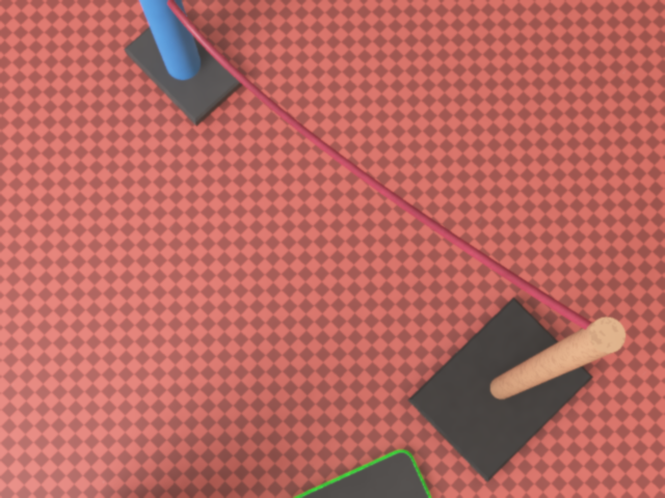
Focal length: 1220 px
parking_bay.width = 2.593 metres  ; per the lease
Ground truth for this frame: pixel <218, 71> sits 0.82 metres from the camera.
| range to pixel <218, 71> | 0.82 metres. |
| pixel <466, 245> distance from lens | 0.561 metres. |
